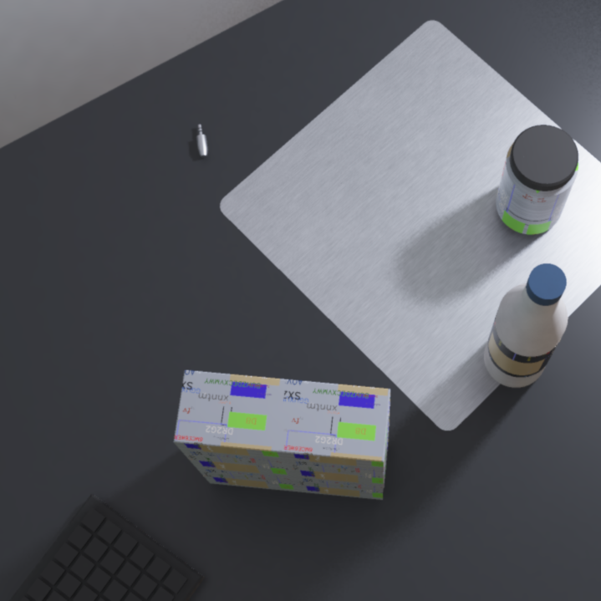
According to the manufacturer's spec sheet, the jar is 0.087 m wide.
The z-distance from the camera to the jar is 1.438 m.
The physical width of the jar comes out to 0.087 m.
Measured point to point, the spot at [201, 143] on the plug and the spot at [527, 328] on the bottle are 0.573 m apart.
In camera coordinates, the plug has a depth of 1.625 m.
